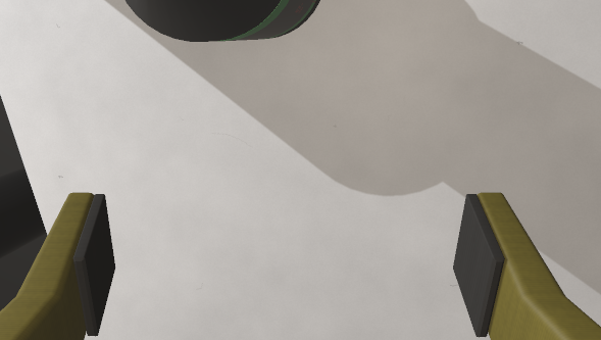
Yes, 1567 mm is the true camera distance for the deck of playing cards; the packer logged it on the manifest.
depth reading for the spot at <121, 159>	402 mm
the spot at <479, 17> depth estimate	359 mm
